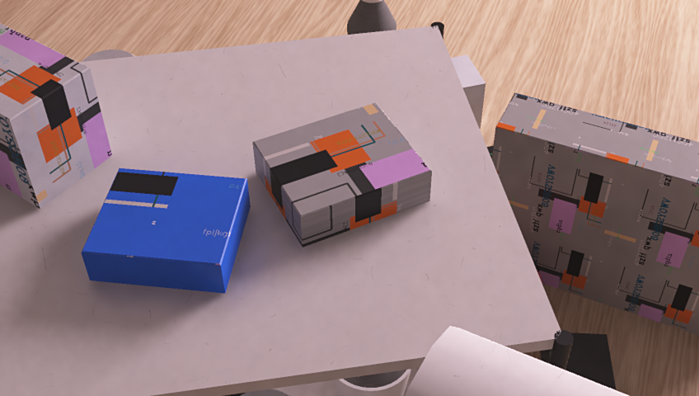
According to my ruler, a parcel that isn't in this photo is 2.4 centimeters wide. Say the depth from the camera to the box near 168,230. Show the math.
Actual size ≈ 8.6 cm
Edges: (94, 222), (240, 236)
Apparent size = √((240 - 94)² + (236 - 222)²) = 147 px
Focal length ≈ 920 px
Depth = focal length · actual size / apparent size = 920 · 8.6 / 147 = 53.8 cm
